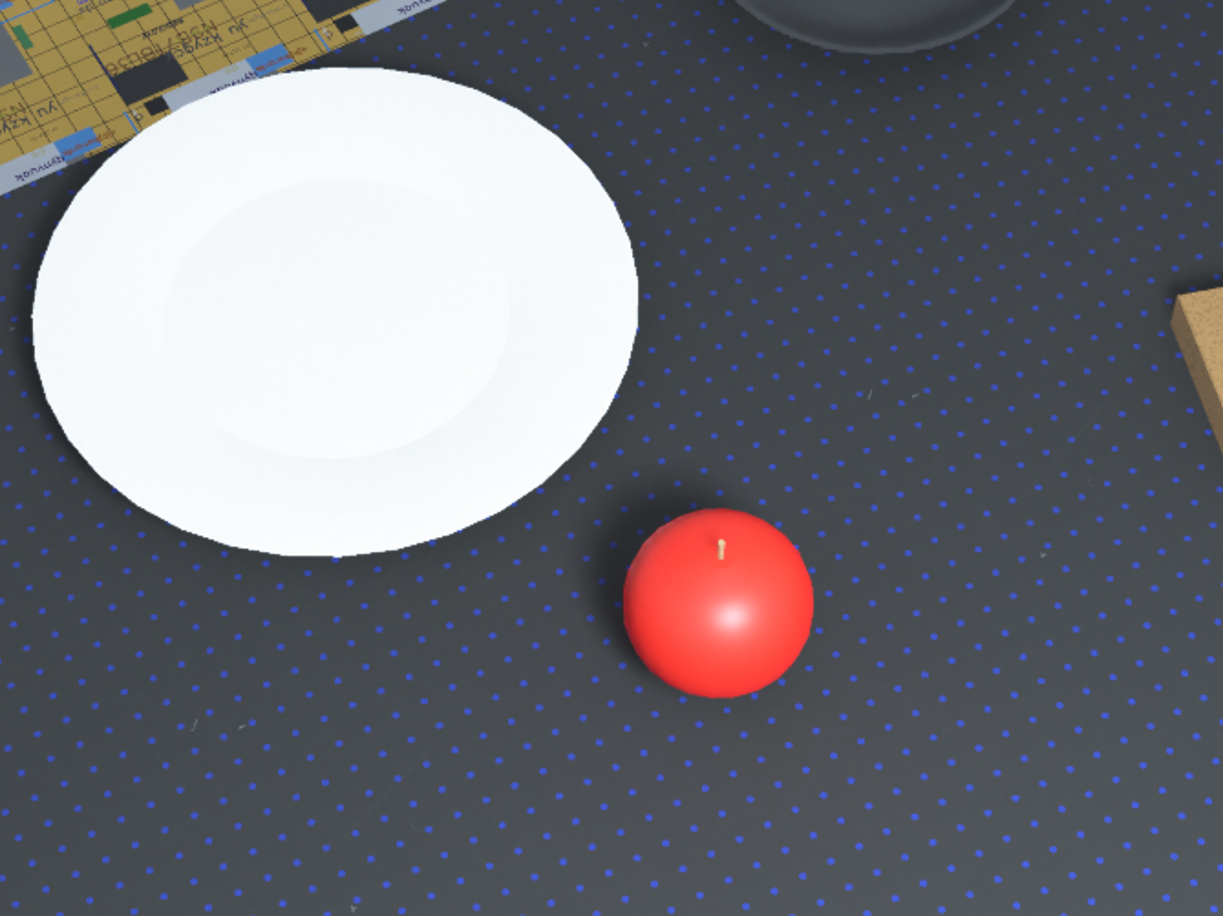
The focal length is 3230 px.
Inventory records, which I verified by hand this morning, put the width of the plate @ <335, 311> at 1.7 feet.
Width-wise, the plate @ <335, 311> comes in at 1.7 feet.
